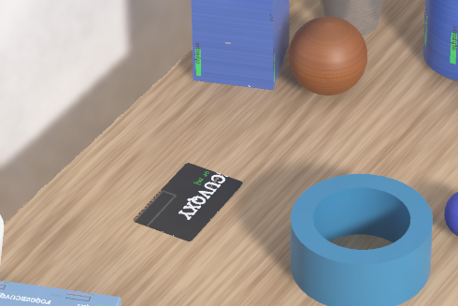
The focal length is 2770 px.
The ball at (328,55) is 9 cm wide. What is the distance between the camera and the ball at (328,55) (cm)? The depth is 320 cm.
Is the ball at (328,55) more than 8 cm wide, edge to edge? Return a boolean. True
